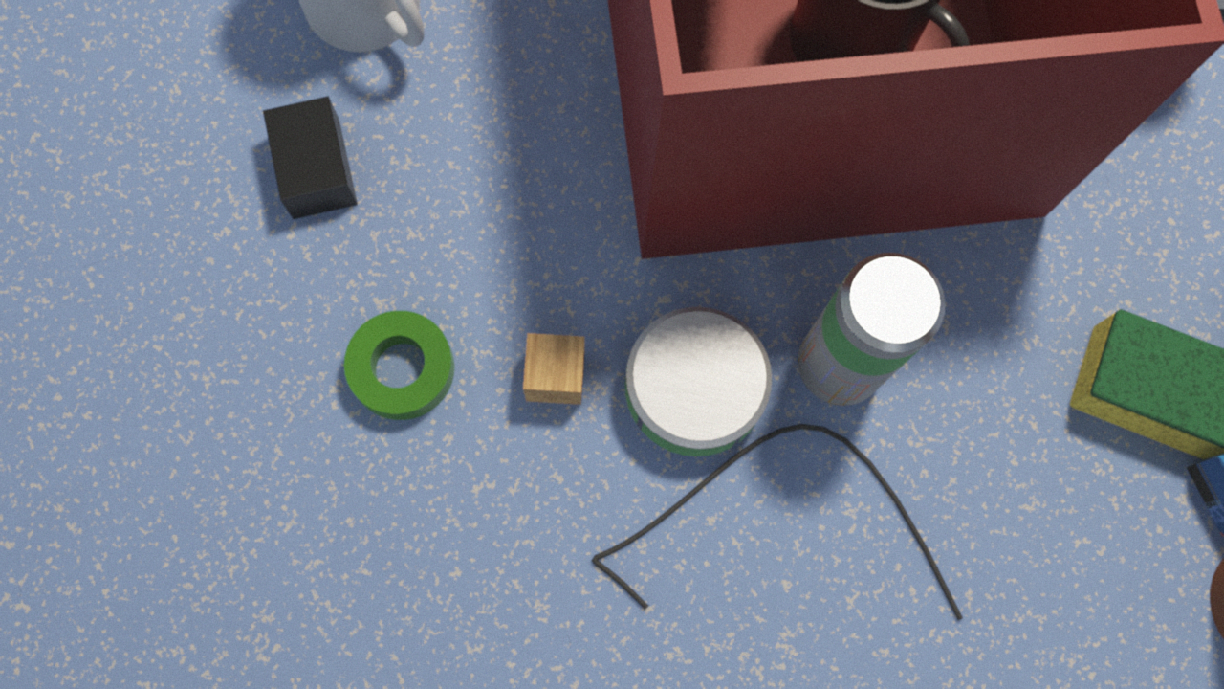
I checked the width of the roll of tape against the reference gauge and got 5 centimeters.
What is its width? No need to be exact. 5 centimeters
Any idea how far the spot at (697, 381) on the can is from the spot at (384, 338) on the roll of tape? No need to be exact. 15 centimeters
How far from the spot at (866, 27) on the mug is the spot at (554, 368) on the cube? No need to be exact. 22 centimeters
